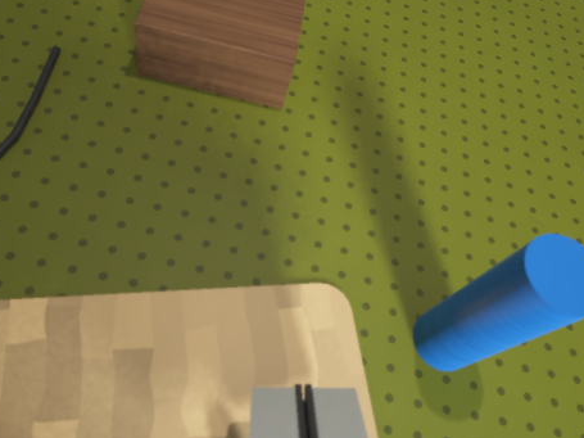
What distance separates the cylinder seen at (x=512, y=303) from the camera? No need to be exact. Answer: 0.12 meters.
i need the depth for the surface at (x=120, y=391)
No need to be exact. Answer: 0.14 meters.
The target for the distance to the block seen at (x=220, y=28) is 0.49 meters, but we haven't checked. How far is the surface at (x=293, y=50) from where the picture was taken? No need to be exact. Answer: 0.19 meters.
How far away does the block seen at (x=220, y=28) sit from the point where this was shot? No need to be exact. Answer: 0.19 meters.
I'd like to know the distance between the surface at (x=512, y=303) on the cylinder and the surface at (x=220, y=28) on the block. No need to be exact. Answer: 0.14 meters.
